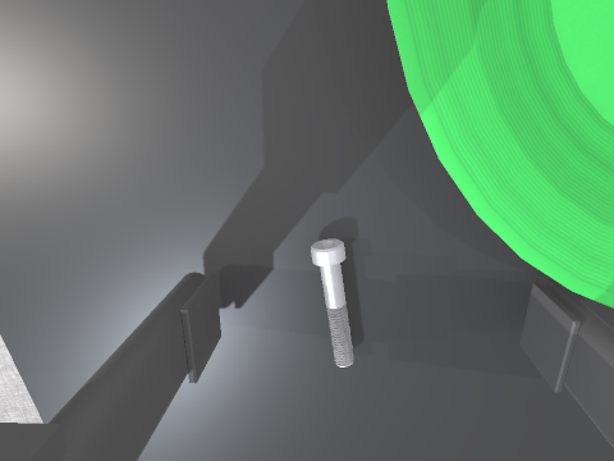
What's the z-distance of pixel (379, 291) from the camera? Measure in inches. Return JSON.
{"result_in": 4.3}
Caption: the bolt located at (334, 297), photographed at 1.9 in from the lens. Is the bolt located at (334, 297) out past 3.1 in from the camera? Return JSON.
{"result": false}
